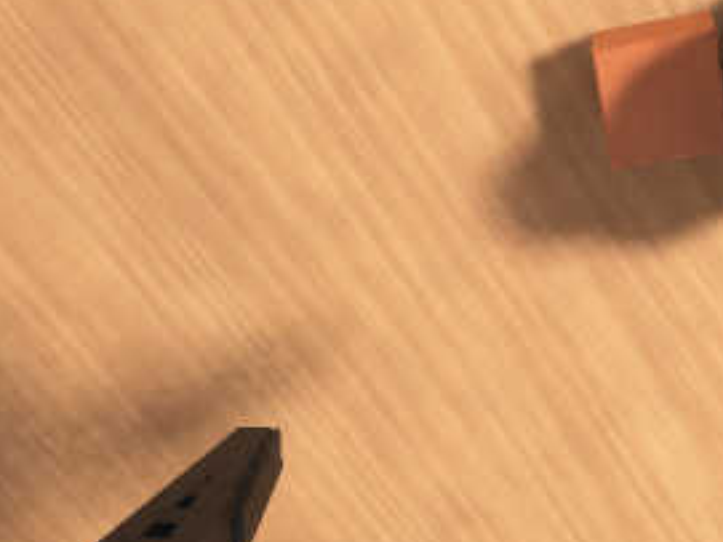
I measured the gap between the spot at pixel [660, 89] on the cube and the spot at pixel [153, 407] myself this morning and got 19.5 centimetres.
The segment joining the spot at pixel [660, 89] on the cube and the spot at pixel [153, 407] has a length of 19.5 centimetres.
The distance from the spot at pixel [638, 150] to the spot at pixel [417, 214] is 7.6 centimetres.
